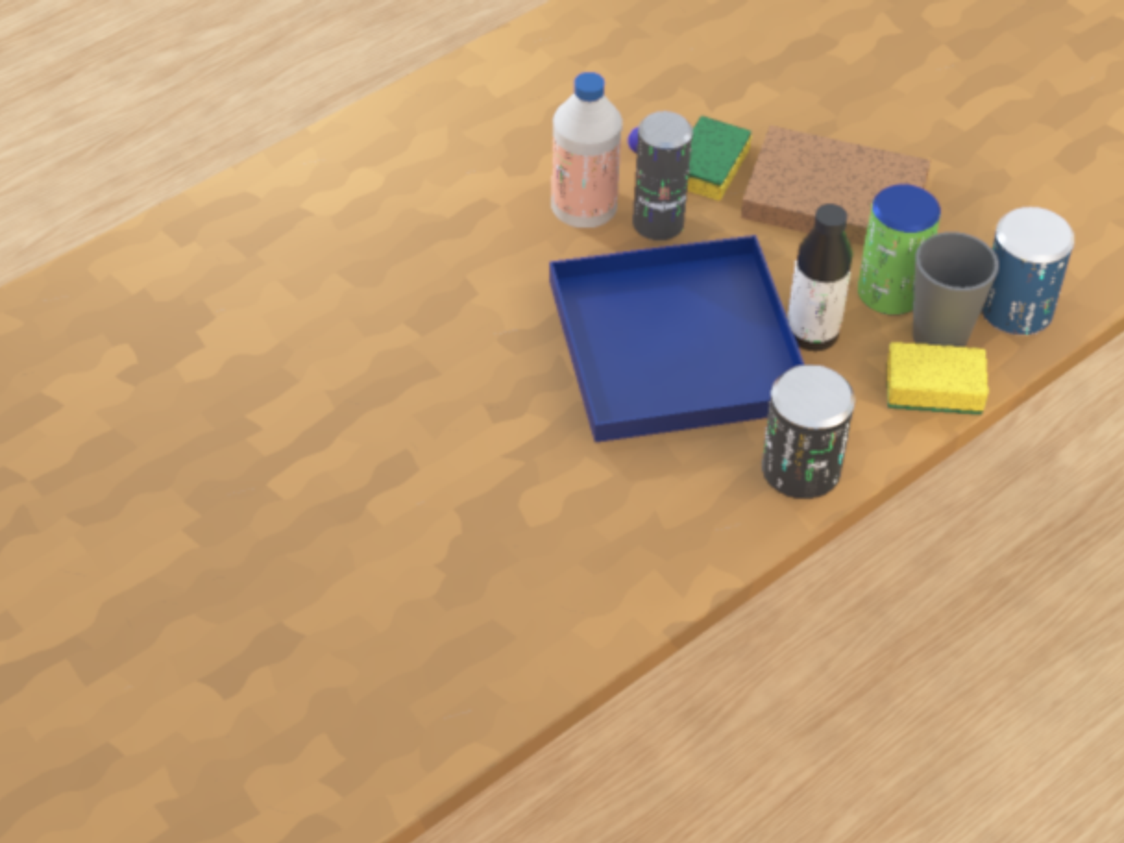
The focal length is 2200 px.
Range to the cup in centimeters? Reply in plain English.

The z-distance from the camera to the cup is 205 centimeters.

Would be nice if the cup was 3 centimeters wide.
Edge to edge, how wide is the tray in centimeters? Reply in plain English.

In reality, the tray is 22 centimeters wide.

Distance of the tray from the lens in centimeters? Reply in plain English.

The camera depth at the tray is 214 centimeters.

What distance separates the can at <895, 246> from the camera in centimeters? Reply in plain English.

Along the camera's viewing axis, the can at <895, 246> is 209 centimeters out.

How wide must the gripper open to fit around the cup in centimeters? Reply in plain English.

The physical width of the cup comes out to 7 centimeters.

